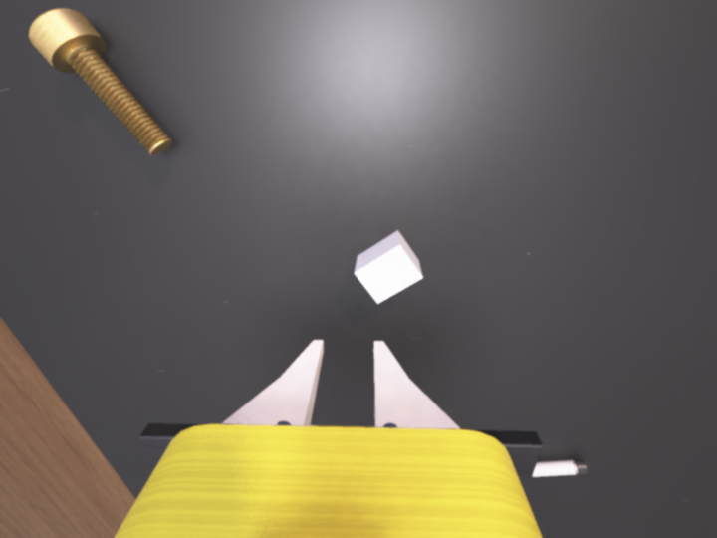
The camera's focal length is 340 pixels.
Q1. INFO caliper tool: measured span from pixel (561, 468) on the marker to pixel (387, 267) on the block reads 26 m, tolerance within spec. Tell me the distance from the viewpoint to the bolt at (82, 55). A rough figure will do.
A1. 18 centimeters.

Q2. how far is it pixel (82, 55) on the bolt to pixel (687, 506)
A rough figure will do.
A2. 60 centimeters.

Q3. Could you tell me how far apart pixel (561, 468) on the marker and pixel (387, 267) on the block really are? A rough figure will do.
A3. That 26 m doesn't fit this picture. I'd estimate 26 centimeters.

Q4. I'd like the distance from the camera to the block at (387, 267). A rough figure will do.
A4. 21 centimeters.

